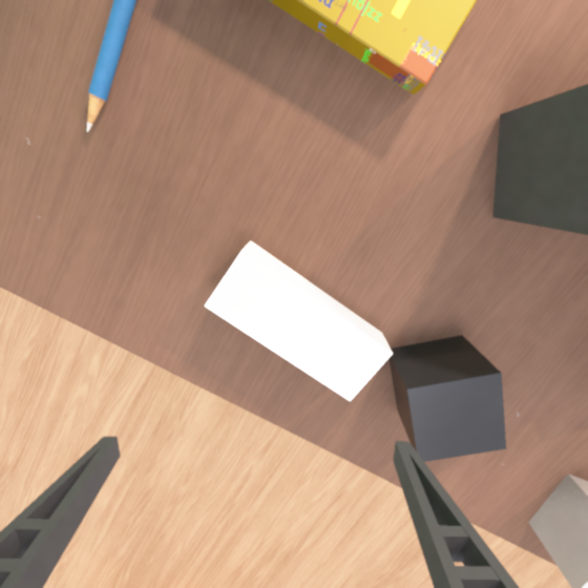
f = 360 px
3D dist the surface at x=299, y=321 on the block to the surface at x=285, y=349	19 millimetres.
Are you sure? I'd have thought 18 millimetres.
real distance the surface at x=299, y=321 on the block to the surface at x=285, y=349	19 millimetres.
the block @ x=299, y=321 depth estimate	206 millimetres.
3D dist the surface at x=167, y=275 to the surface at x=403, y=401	167 millimetres.
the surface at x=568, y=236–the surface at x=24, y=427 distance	1340 millimetres.
